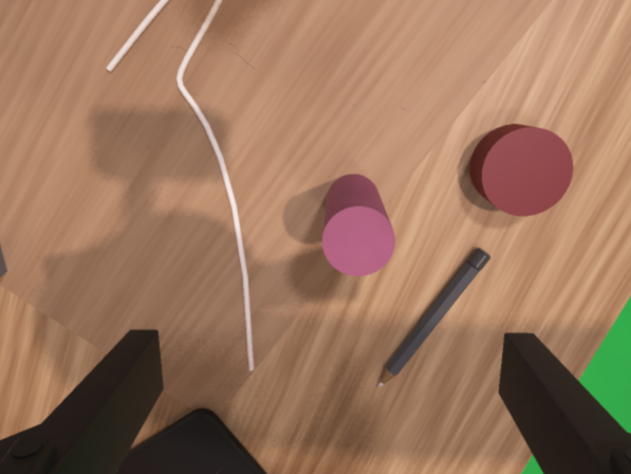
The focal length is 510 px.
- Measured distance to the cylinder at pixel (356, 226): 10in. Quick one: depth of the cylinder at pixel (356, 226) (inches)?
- Using the given value, 10in.
